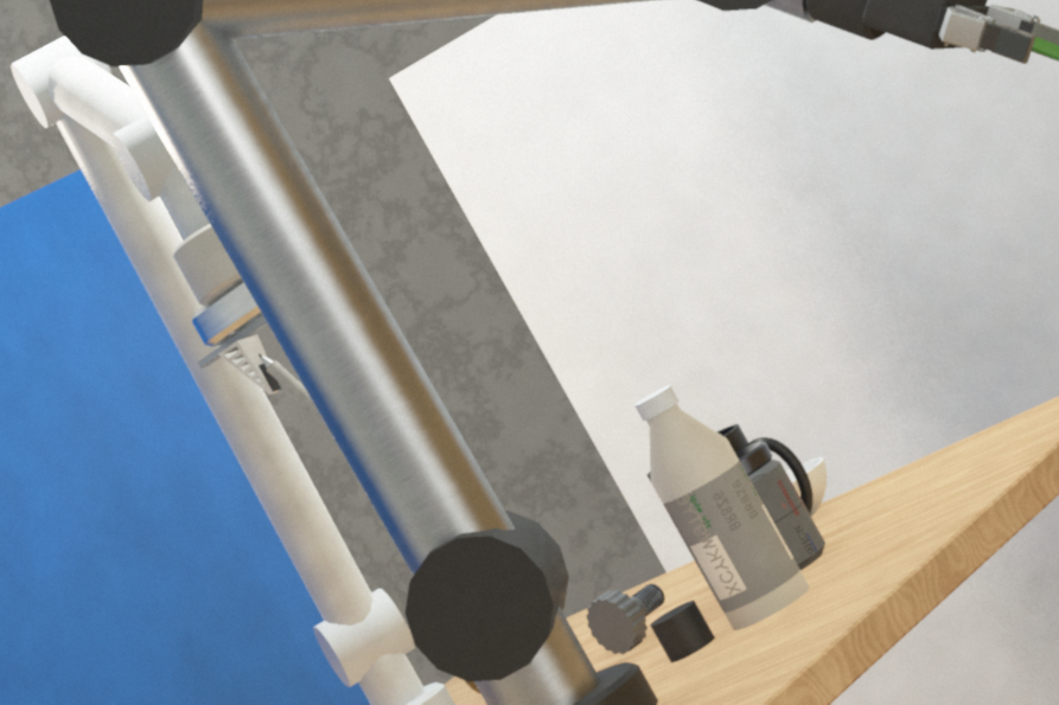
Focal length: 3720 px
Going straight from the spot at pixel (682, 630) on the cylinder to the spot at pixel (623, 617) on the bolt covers 0.6 feet.
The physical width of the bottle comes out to 0.2 feet.
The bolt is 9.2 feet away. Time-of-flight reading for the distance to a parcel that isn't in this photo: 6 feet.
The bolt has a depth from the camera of 9.2 feet.
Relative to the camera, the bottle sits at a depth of 8.6 feet.
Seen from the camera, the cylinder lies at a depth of 8.7 feet.
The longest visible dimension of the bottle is 0.6 feet.
